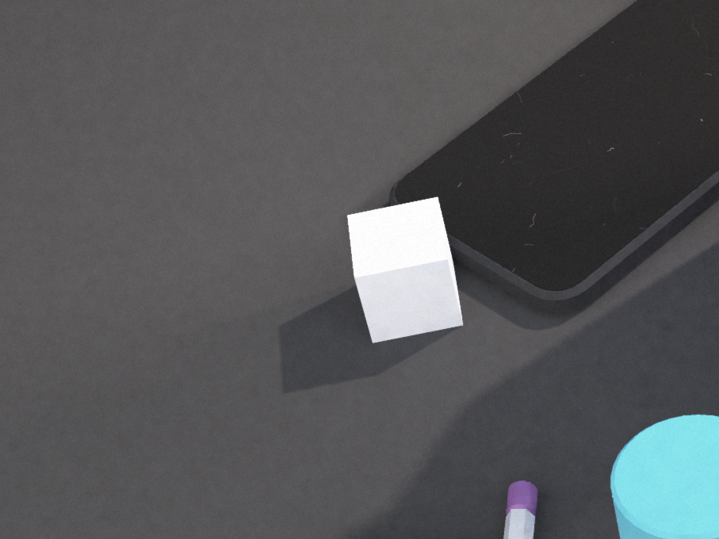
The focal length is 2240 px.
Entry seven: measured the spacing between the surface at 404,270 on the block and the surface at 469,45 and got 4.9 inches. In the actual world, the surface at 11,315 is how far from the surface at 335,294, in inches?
3.8 inches
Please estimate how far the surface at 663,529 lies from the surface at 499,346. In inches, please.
5.4 inches
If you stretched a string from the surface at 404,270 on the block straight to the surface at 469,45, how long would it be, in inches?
Using the given value, 4.9 inches.
